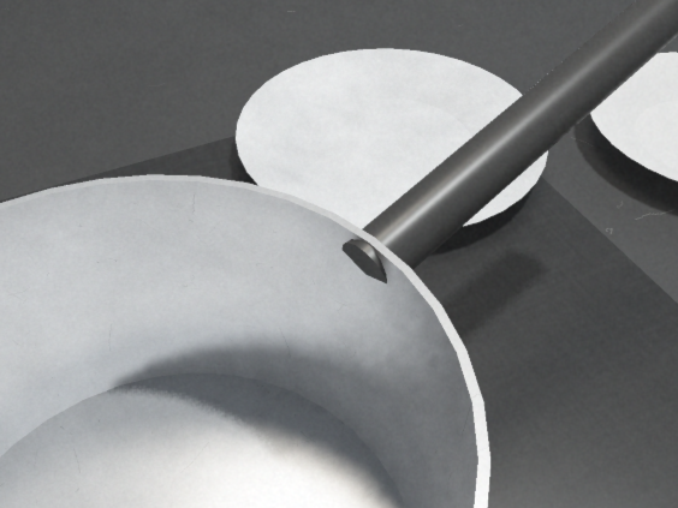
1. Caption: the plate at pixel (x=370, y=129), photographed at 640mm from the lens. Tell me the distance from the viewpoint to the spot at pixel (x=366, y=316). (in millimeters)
356mm.
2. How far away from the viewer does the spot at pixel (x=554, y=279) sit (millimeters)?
The depth is 524mm.
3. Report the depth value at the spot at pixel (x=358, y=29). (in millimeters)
The camera is 777mm from the spot at pixel (x=358, y=29).
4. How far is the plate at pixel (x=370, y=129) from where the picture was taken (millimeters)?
Based on your figure, 640mm.
